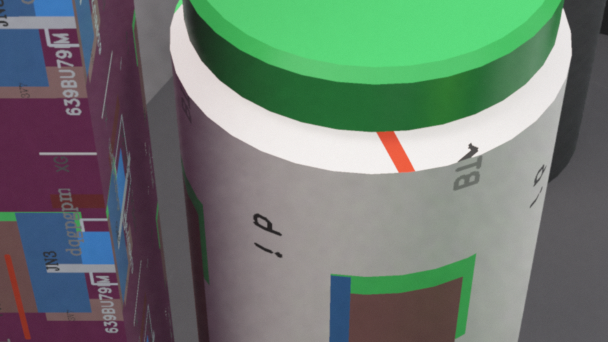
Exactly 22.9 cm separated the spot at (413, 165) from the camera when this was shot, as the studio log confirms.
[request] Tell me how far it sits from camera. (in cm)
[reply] 22.9 cm.
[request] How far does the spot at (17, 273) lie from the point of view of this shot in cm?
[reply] 23.8 cm.
